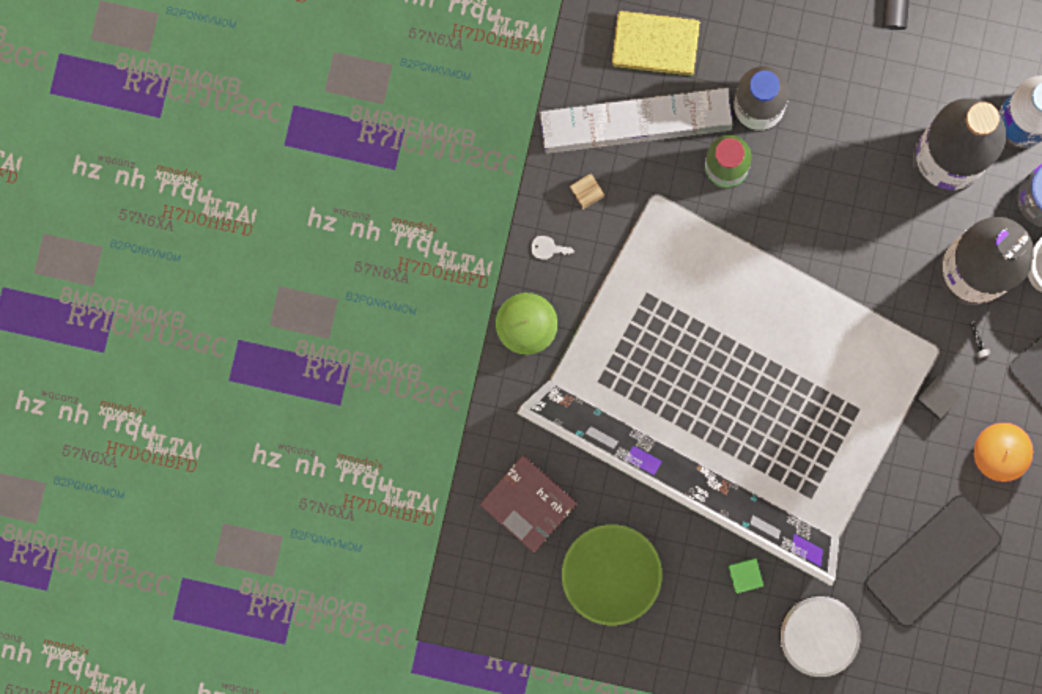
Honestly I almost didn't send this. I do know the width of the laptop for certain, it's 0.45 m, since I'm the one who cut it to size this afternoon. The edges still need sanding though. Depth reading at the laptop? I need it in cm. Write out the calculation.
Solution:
Actual size ≈ 45.0 cm (from the question)
Edges: (590, 305), (879, 463)
Size in pixels = √((879 - 590)² + (463 - 305)²) = 329 px
Focal length ≈ 2550 px
Depth = focal length × actual size / size in pixels = 2550 × 45.0 / 329 = 348.8 cm
